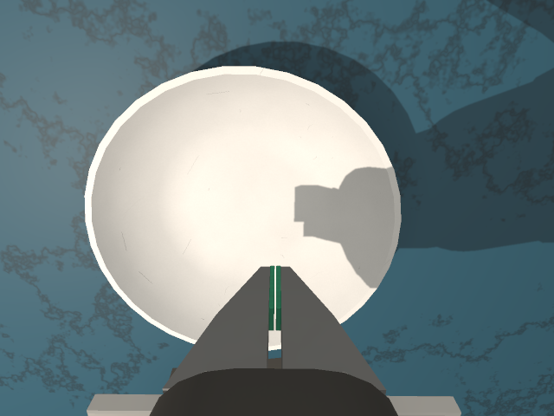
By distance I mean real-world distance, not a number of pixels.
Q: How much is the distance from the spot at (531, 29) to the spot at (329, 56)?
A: 96 millimetres
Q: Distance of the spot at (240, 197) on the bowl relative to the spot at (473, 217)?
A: 135 millimetres
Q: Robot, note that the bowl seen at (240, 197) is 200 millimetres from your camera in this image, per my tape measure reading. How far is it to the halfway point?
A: 100 millimetres
